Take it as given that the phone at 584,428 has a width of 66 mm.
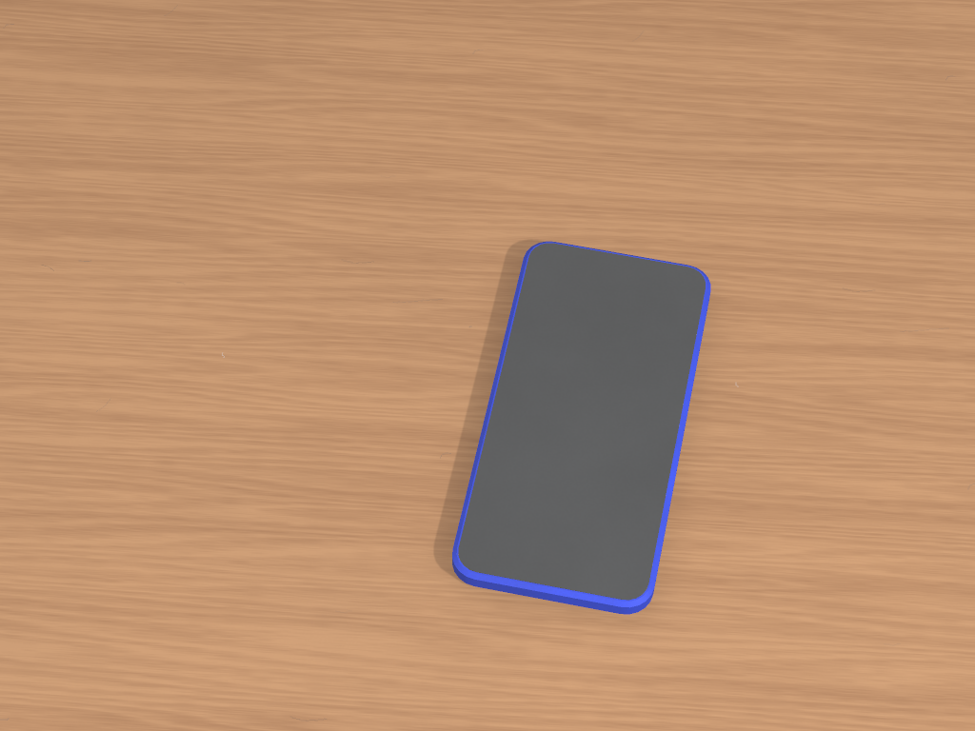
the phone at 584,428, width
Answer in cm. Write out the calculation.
Actual span = 6.6 cm (as stated)
There's nothing to calculate: the width is 6.6 cm.
